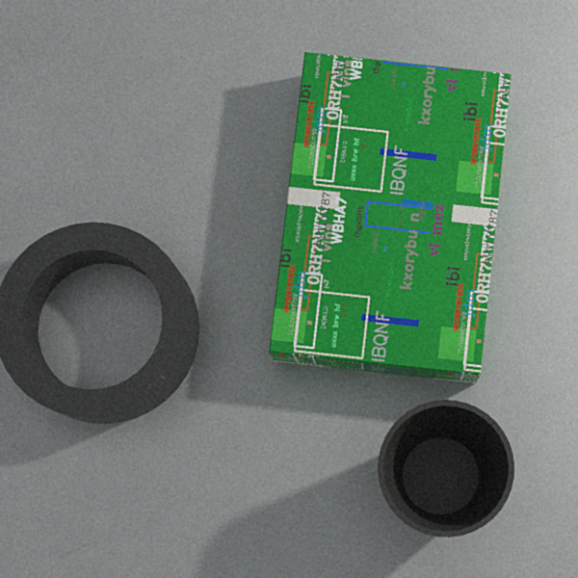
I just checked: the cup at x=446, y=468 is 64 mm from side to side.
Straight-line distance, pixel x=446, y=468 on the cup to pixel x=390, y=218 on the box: 135 mm.
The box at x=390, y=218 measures 106 mm across.
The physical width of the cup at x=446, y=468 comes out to 64 mm.
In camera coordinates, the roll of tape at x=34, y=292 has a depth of 949 mm.
